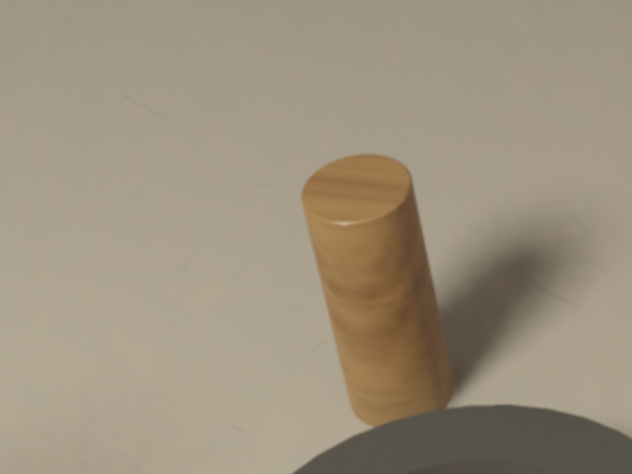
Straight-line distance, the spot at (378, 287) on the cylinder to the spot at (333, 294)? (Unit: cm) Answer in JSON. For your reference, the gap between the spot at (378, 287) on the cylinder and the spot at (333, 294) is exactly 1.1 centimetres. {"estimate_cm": 1.1}
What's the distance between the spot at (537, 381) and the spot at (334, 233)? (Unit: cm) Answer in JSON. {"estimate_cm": 6.4}
